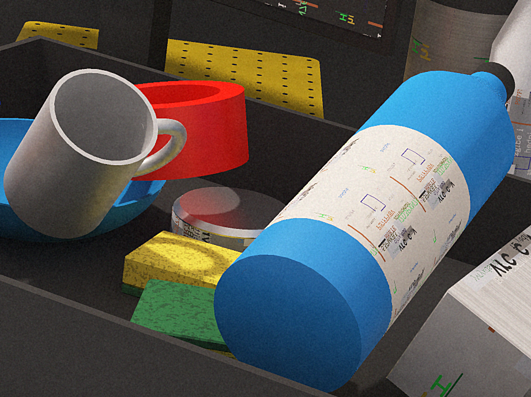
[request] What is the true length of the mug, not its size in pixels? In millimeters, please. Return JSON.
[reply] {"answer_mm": 112}
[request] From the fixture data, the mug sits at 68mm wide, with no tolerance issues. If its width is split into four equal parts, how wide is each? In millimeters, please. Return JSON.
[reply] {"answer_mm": 17}
